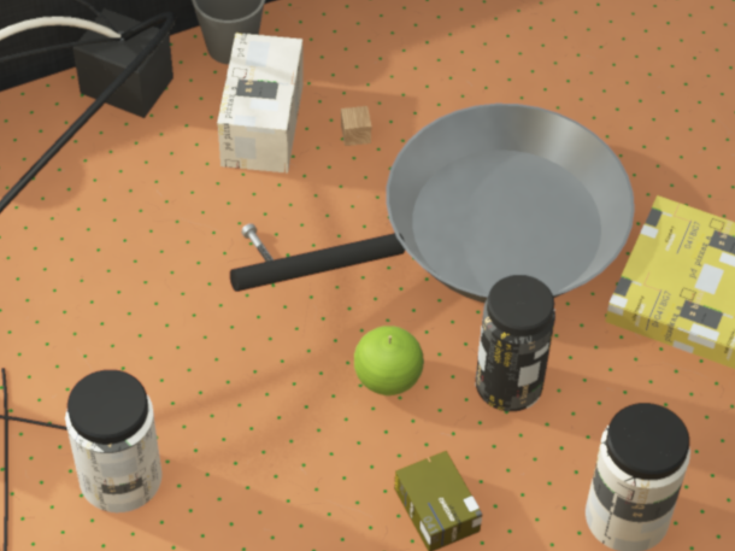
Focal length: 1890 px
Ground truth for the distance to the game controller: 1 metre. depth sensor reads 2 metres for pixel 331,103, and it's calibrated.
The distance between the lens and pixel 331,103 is 2 metres.
